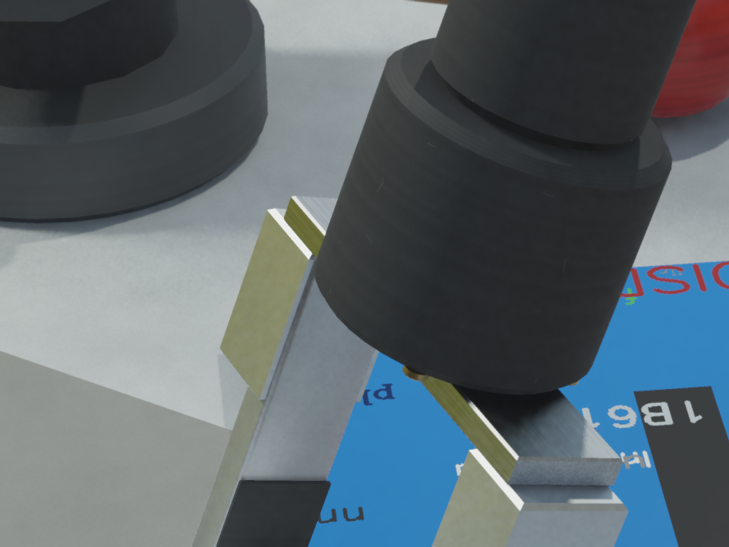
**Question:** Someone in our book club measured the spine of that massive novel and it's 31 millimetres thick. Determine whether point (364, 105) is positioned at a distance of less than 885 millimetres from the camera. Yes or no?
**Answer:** no

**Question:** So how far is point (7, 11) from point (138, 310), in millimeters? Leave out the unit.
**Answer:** 103

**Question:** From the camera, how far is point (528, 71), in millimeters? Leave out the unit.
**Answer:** 577

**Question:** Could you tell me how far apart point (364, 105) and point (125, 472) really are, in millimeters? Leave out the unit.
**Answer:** 228

